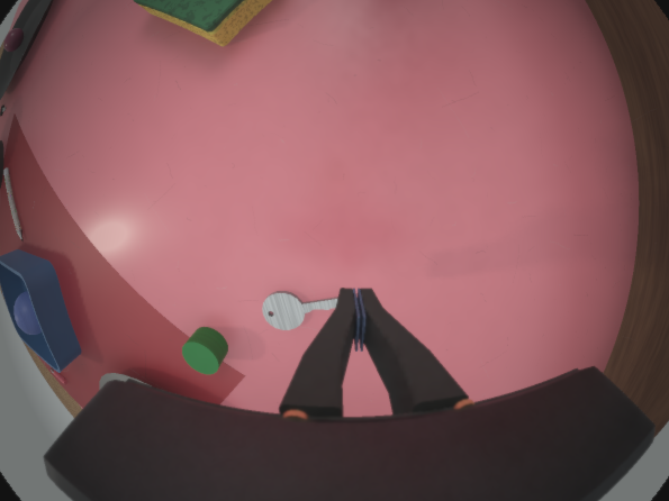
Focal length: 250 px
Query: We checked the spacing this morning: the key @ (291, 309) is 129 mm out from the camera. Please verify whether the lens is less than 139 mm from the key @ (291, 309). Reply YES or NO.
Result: YES
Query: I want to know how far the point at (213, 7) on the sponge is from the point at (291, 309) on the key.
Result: 161 mm
